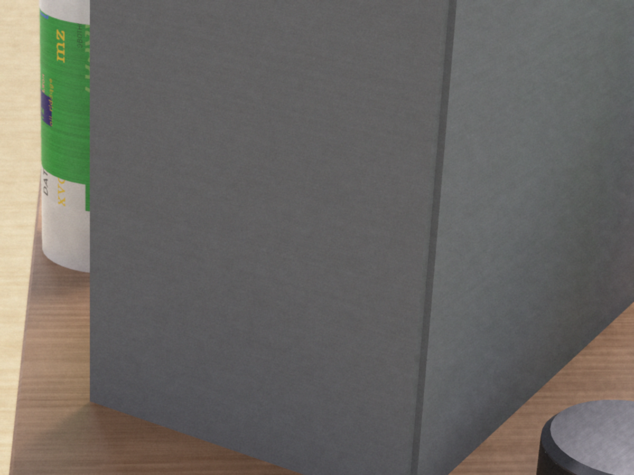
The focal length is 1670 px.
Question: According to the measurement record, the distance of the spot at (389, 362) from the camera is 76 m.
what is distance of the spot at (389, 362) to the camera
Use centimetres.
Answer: That 76 m doesn't fit this picture. I'd estimate 76 cm.

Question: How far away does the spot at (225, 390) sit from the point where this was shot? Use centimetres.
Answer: 81.5 cm, roughly.

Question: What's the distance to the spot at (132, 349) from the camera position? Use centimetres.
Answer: That's 83.8 cm.

